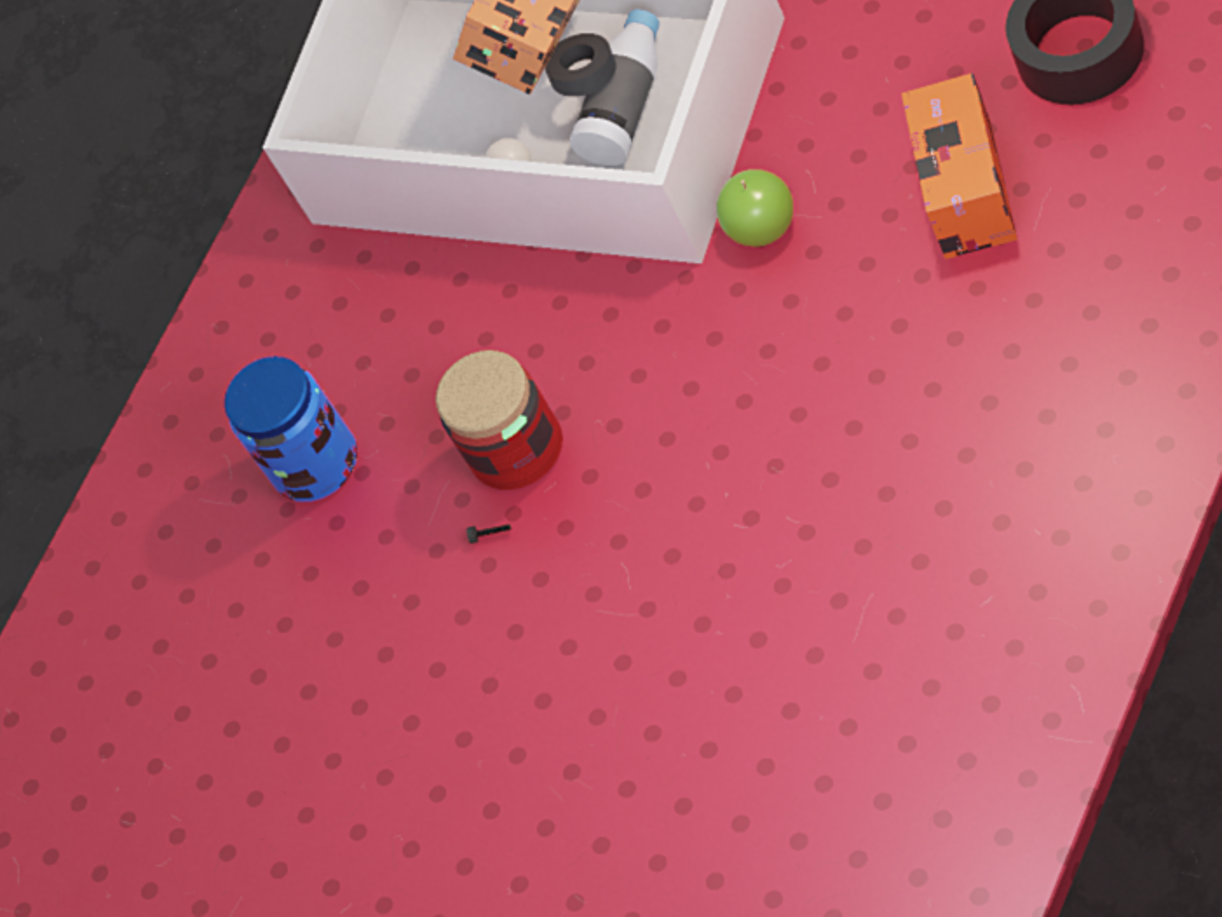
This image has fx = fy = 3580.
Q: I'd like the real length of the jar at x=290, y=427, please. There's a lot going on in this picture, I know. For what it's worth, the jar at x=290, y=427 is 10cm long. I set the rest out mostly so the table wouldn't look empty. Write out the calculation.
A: Real size ≈ 10.0 cm (your figure)
There's nothing to calculate: the length is 10.0 cm.
